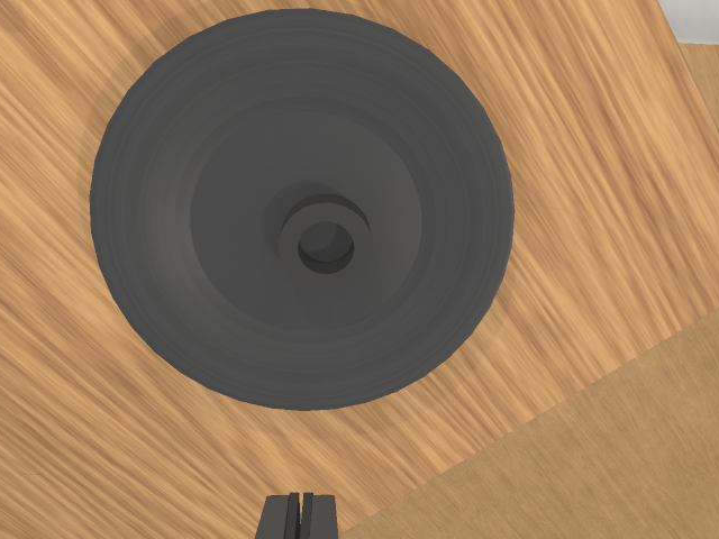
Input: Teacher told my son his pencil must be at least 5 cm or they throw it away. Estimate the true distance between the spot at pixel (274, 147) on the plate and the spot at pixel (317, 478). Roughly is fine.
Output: 24 cm
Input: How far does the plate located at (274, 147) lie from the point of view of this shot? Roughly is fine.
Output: 32 cm
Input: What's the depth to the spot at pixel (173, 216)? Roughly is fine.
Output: 33 cm
